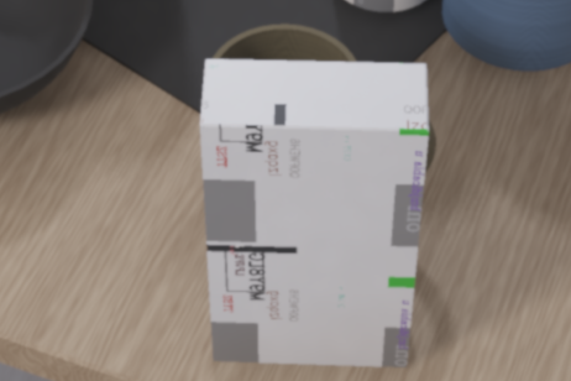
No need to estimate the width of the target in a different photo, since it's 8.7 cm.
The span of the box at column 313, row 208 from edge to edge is 9 cm.
